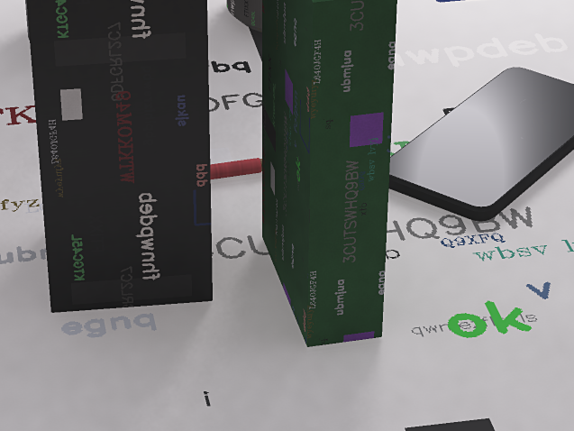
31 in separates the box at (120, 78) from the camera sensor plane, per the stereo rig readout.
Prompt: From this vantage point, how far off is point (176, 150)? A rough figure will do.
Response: The z-distance from the camera to point (176, 150) is 32 in.

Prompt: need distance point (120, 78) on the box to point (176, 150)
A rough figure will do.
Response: The straight-line distance between point (120, 78) on the box and point (176, 150) is 2 in.

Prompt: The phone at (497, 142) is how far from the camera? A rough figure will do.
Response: Along the camera's viewing axis, the phone at (497, 142) is 38 in out.

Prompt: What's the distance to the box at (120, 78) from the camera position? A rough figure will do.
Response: The box at (120, 78) has a depth from the camera of 31 in.

